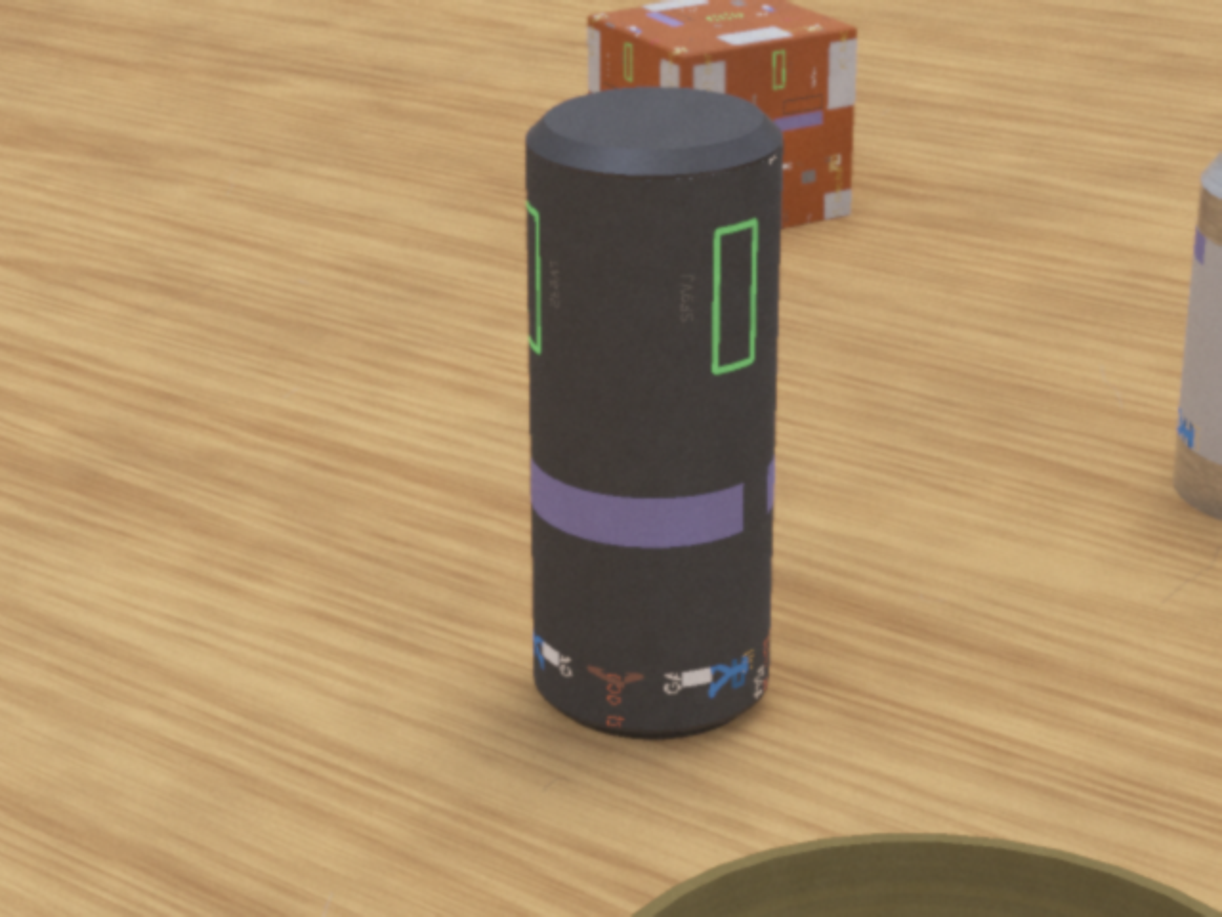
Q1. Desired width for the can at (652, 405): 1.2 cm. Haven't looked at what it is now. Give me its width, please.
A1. 5.2 cm

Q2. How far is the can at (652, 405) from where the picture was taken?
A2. 53.2 cm

